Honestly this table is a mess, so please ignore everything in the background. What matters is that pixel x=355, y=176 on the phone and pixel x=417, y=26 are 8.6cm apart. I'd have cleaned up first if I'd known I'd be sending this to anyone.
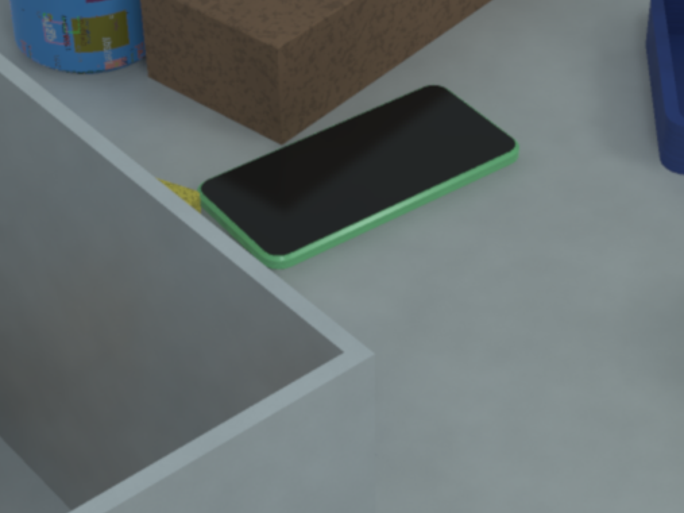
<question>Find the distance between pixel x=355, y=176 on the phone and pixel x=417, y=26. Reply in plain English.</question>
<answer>Straight line: 8.6cm.</answer>
